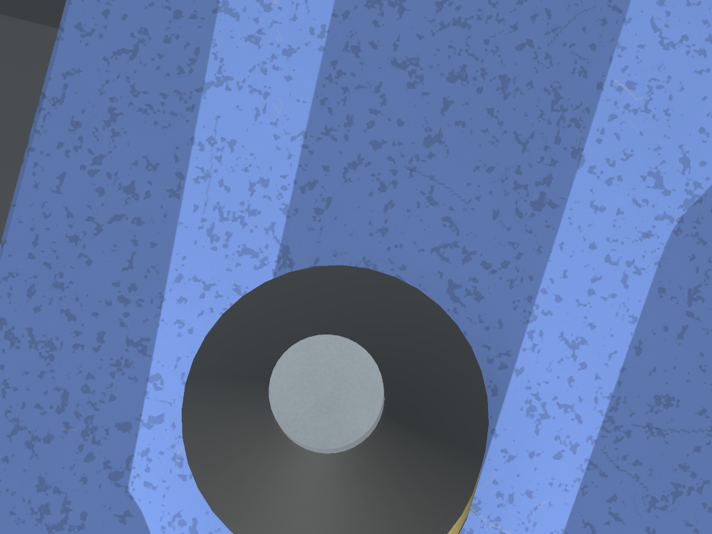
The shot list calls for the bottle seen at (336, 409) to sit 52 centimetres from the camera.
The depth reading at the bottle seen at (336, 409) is 80 centimetres.
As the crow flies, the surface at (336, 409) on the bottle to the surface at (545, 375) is 32.1 centimetres.
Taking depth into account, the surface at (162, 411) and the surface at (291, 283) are 24.8 centimetres apart.
